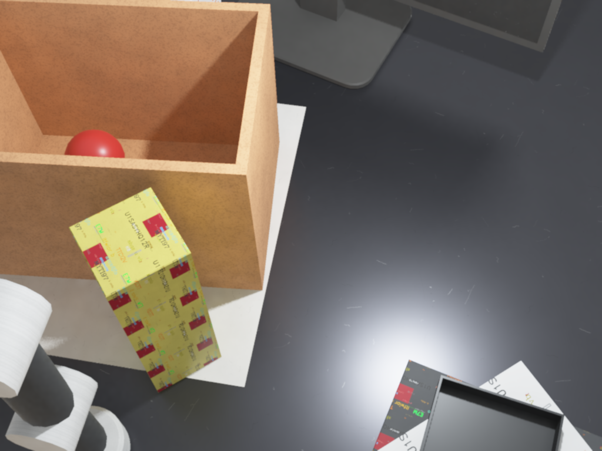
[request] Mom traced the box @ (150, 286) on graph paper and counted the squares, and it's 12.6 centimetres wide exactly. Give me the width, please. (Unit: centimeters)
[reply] 12.6
